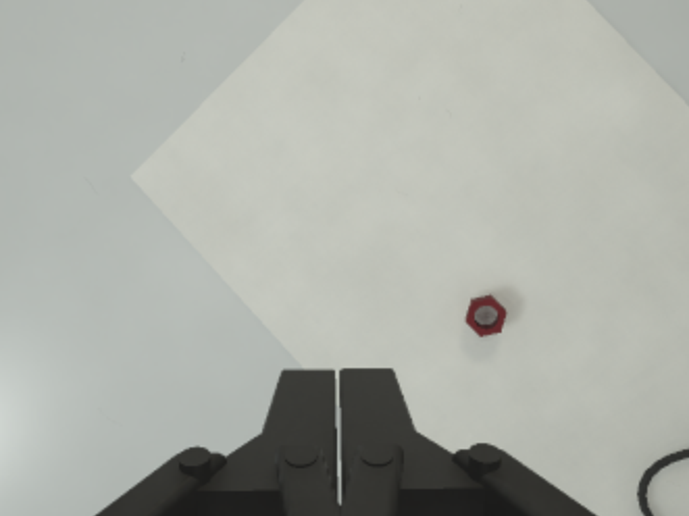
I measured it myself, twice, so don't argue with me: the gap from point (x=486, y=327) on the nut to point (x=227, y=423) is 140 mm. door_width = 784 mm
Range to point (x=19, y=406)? 406 mm
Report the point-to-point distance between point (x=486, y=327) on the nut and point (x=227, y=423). 140 mm
